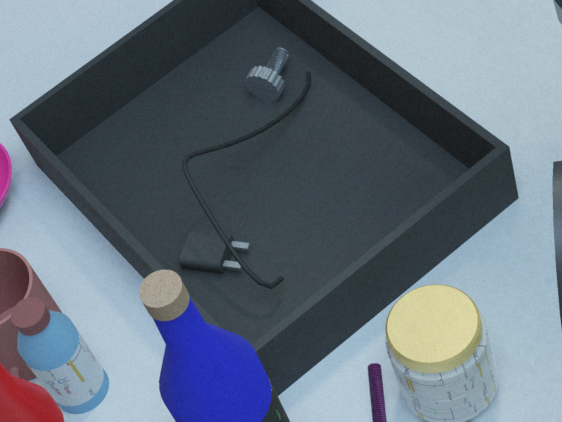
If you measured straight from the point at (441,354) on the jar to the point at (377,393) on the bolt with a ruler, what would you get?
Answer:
About 10.8 cm apart.
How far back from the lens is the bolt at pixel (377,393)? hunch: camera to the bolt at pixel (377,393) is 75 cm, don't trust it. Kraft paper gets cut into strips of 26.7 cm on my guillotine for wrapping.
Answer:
Depth: 117 cm.
